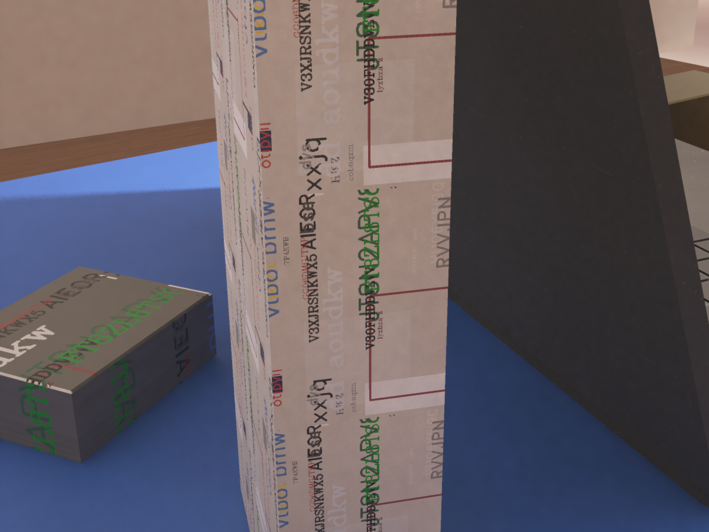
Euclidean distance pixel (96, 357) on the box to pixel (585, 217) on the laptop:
6.9 inches.
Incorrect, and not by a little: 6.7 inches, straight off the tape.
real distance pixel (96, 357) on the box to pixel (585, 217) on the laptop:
6.7 inches.
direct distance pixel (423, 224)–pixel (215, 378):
8.1 inches.
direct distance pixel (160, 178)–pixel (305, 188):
17.1 inches.
